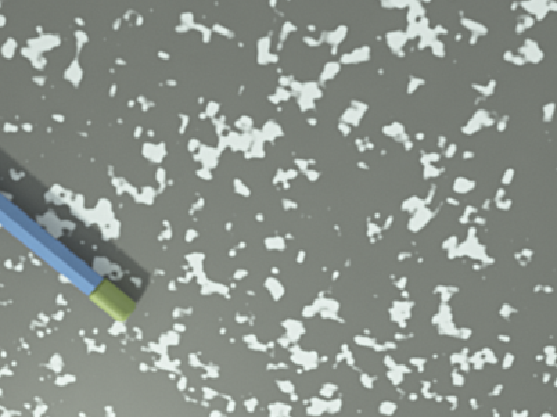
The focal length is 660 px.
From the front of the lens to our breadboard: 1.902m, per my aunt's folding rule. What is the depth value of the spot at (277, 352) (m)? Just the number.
0.228
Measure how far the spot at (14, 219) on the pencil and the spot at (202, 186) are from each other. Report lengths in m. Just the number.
0.059
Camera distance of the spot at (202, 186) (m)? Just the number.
0.209
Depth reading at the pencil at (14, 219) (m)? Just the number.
0.214
